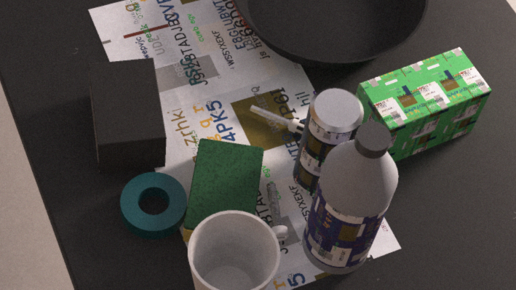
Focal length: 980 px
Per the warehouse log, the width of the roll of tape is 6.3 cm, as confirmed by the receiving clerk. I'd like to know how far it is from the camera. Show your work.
Physical span ≈ 6.3 cm (your figure)
Endpoints: (120, 206), (186, 206)
Apparent span = 186 - 120 = 66 px
Distance from the camera = focal length × physical span / apparent span = 980 × 6.3 / 66 = 93.5 cm
